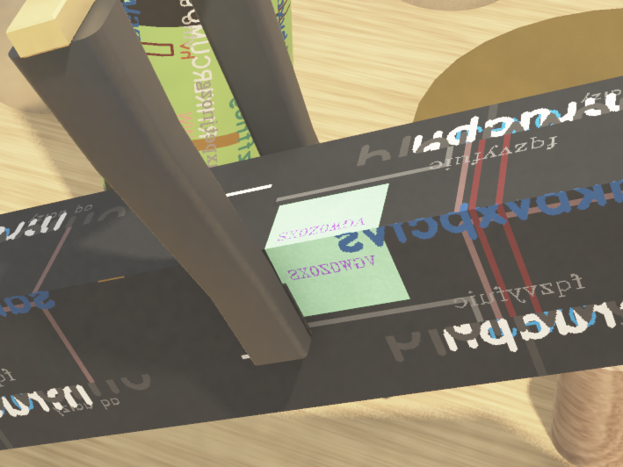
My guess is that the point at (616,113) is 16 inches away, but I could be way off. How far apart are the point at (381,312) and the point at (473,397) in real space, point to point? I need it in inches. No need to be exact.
7 inches
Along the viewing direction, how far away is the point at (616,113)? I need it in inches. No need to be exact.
10 inches
